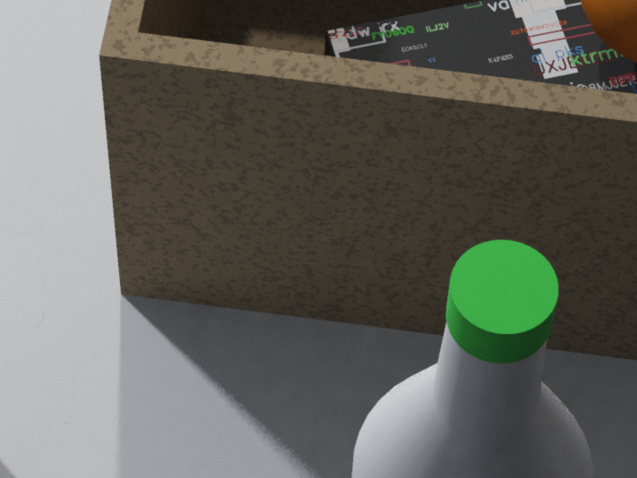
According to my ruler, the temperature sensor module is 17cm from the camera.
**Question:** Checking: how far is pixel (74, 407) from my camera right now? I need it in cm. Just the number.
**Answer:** 100

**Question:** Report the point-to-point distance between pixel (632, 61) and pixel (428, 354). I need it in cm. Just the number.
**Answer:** 14.5

